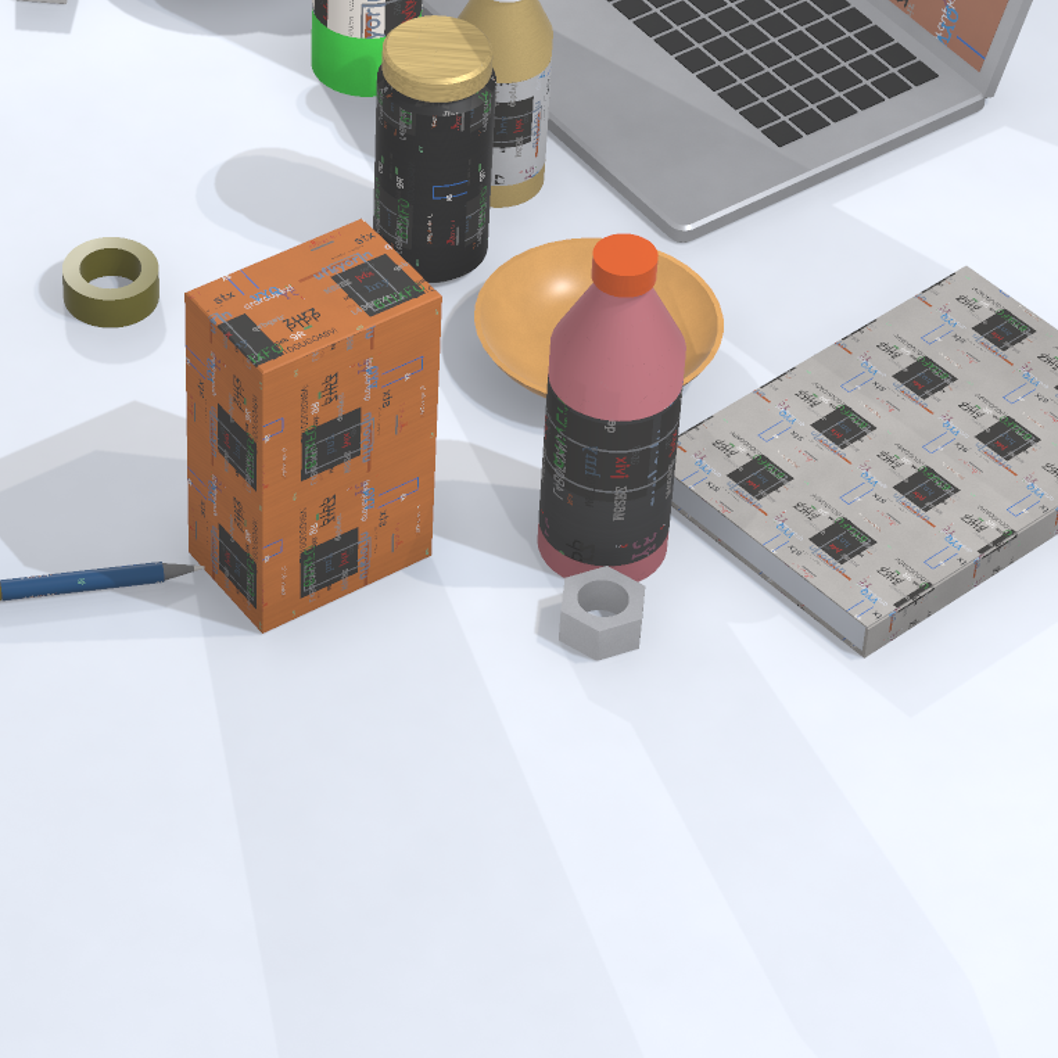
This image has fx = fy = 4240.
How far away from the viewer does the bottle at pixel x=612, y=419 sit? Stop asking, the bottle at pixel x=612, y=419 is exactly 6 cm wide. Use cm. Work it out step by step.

Real size ≈ 6.0 cm (your figure)
Edge pixels: (547, 402), (680, 411)
Apparent size = √((680 - 547)² + (411 - 402)²) = 133 px
Depth = focal length · real size / apparent size = 4240 · 6.0 / 133 = 191.3 cm
